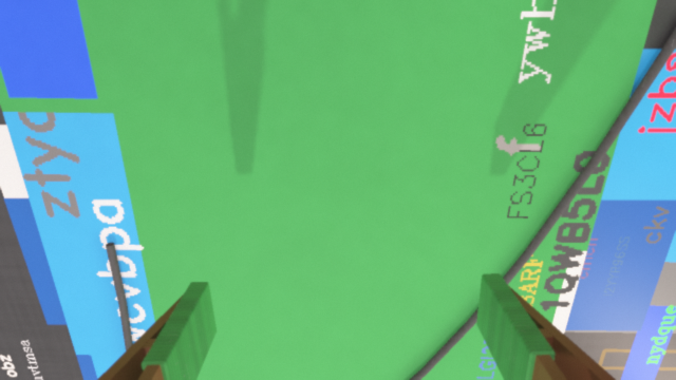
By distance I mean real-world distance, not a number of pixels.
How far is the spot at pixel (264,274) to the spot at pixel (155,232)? About 4.6 centimetres apart.
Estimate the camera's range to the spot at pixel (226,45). Depth: 13.2 centimetres.
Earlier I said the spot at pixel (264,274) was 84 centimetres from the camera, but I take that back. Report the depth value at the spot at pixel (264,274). It's about 16.6 centimetres away.
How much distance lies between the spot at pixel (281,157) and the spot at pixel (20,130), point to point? That's roughly 9.4 centimetres.
